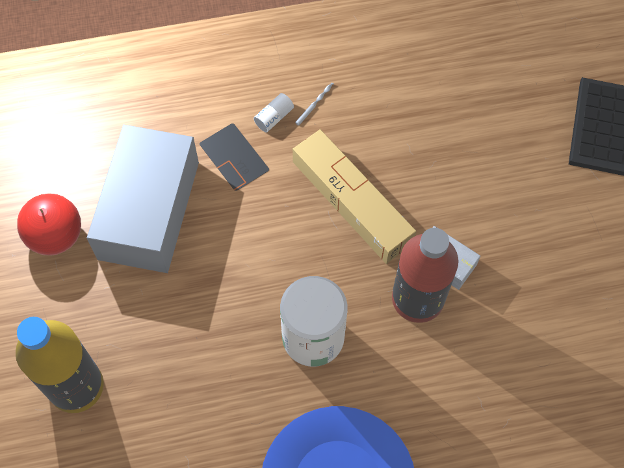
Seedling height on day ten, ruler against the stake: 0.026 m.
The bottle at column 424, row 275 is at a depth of 1.065 m.
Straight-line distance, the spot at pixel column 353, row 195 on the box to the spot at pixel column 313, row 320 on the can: 0.206 m.
